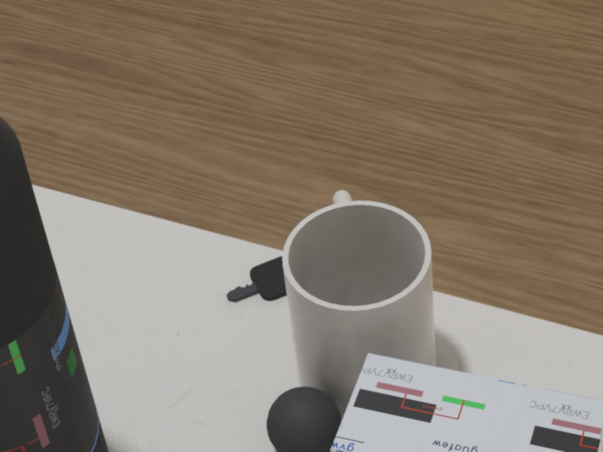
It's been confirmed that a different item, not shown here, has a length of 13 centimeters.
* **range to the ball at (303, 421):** 85 centimeters
